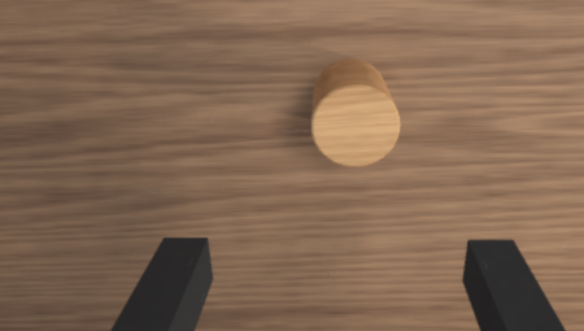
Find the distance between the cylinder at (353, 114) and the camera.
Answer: 19.1 centimeters
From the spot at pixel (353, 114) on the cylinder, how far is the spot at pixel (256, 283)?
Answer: 15.7 centimeters
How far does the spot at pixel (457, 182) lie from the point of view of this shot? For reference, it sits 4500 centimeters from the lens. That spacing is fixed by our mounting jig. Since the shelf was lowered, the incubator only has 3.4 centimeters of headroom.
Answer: About 25.9 centimeters, going by the photo. Is 4500 centimeters a typo?
